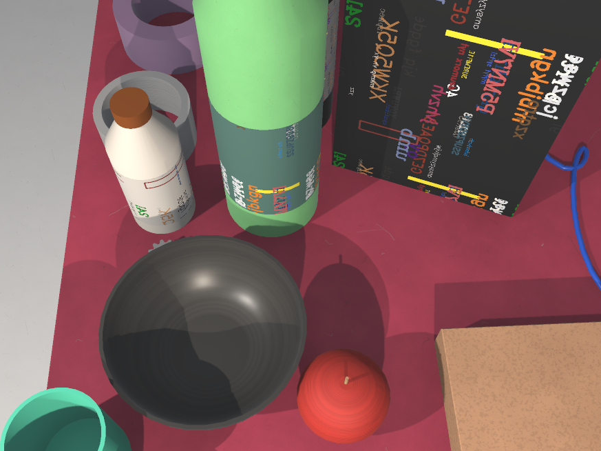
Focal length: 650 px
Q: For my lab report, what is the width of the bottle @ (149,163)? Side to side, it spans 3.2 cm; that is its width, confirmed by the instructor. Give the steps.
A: Real size ≈ 3.2 cm (from the question)
So the width is 3.2 cm.
